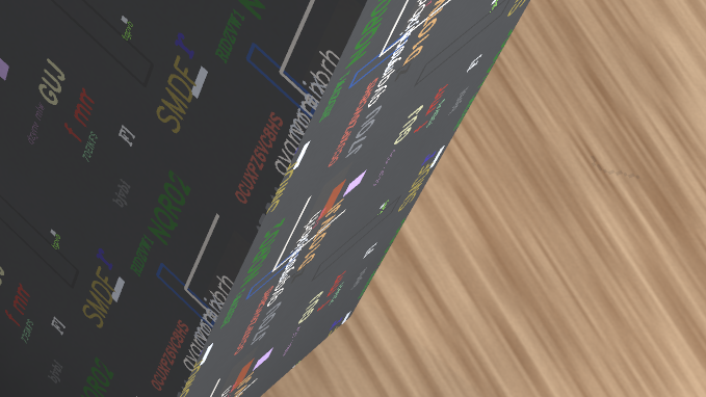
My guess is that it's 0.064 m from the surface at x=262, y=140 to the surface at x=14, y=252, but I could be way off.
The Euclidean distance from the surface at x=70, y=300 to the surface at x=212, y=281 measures 0.041 m.
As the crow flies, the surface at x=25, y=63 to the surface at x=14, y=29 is 0.006 m.
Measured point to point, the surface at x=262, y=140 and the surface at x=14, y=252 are 0.079 m apart.
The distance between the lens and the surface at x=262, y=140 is 0.318 m.
